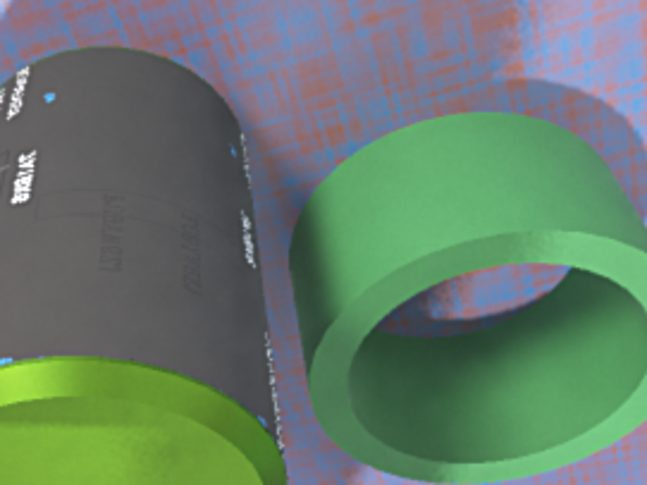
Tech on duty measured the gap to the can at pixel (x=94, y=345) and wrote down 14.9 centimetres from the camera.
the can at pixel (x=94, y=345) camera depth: 14.9 centimetres
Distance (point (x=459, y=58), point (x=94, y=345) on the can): 13.4 centimetres
